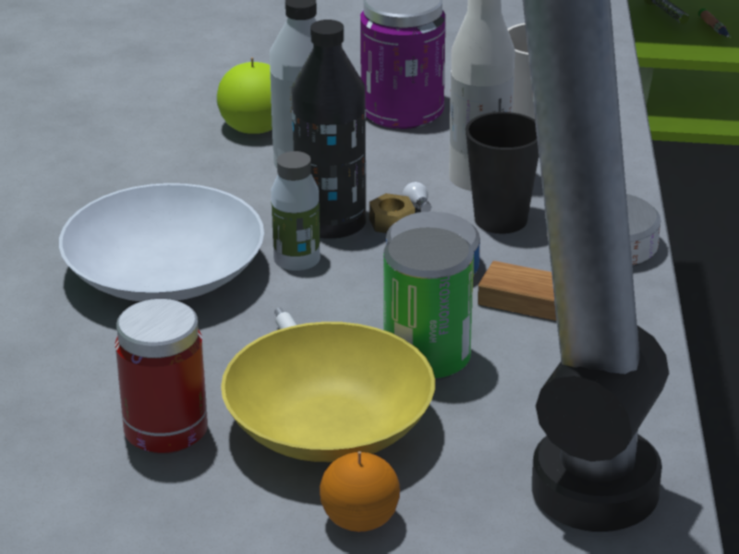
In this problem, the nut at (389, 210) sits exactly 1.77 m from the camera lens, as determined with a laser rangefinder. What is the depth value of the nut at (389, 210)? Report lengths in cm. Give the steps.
Distance ≈ 177.0 cm (given)
So the depth is 177.0 cm.
